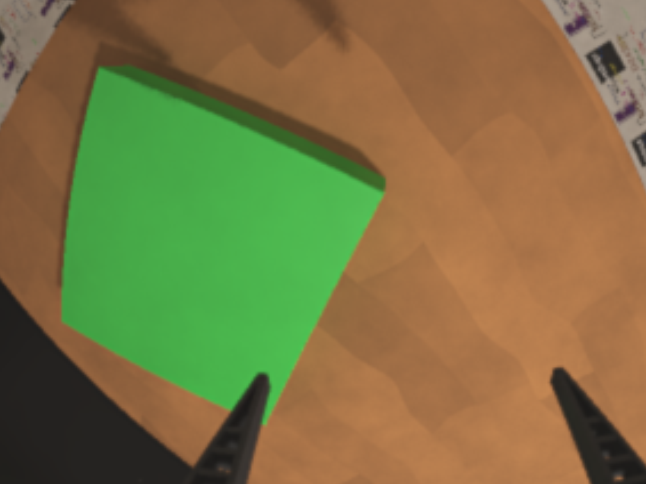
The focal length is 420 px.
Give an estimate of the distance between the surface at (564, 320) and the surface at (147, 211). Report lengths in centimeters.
32.9cm
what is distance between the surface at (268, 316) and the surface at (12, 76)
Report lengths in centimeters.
150.6cm
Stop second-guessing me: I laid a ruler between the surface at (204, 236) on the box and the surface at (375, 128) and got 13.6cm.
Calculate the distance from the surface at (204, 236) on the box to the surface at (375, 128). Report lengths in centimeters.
13.6cm
